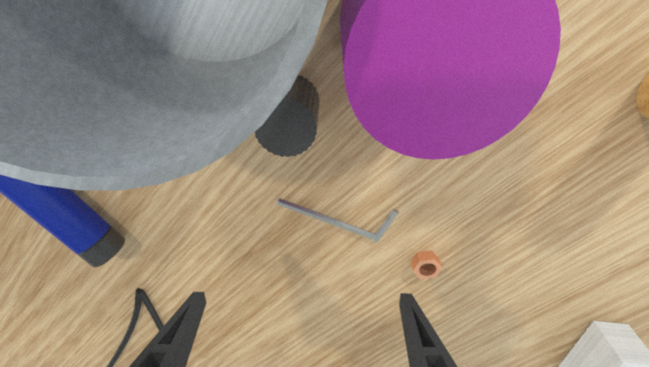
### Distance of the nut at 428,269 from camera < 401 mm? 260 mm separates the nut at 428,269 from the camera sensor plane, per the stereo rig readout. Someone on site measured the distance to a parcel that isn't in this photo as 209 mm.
Yes.

